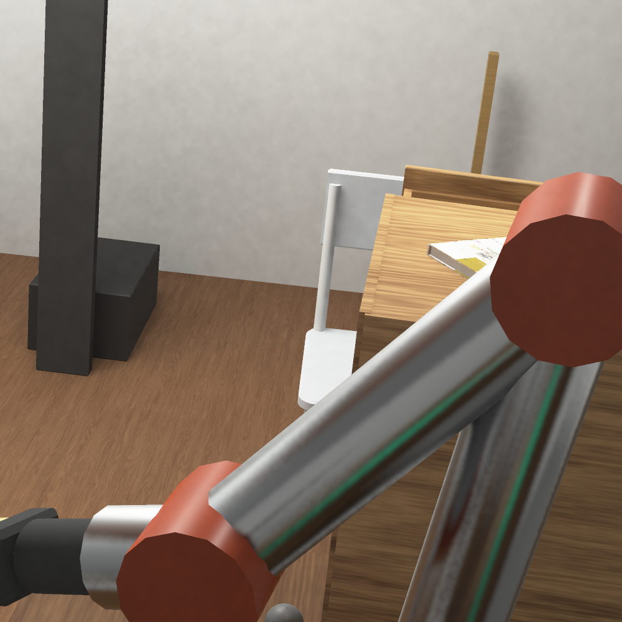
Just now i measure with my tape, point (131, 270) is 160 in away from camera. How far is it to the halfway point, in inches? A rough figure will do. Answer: 80 in
